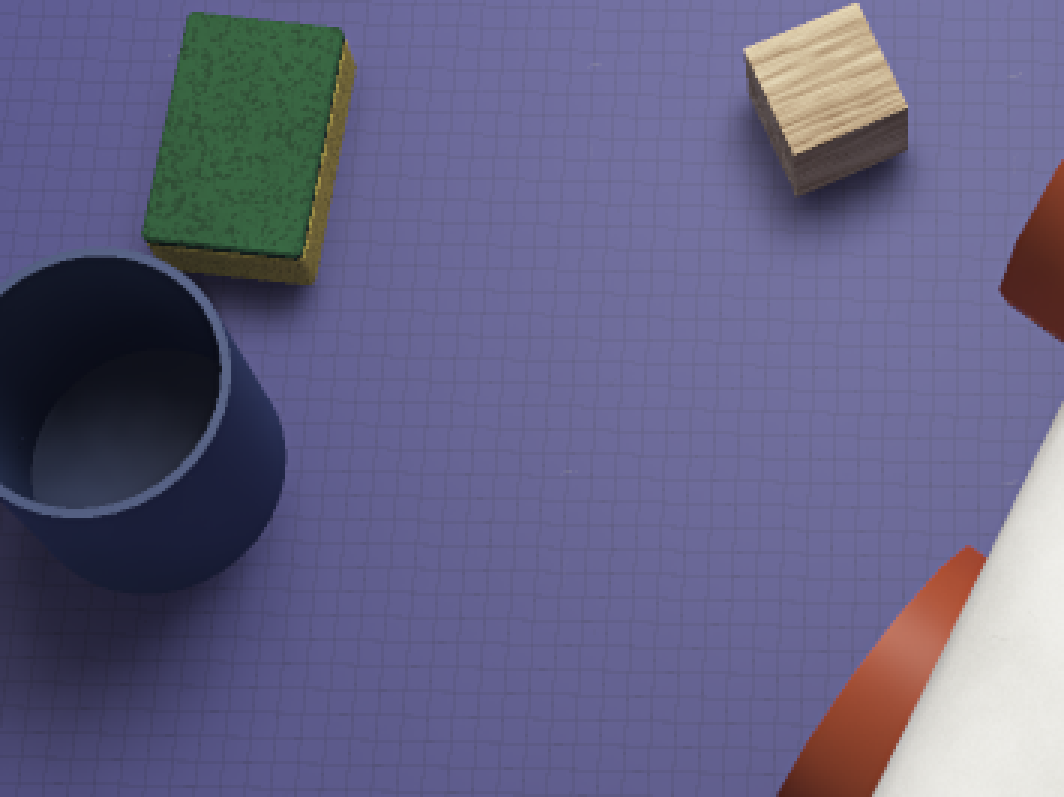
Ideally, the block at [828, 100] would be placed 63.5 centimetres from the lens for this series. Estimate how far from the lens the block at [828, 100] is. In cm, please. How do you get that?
True size: about 4.7 cm
Edge pixels: (766, 125), (889, 72)
Size in the image = sqrt((889 - 766)^2 + (125 - 72)^2) = 134 px
Focal length: about 3340 px
Distance from the camera = focal length * true size / size in the image = 3340 * 4.7 / 134 = 117.1 cm
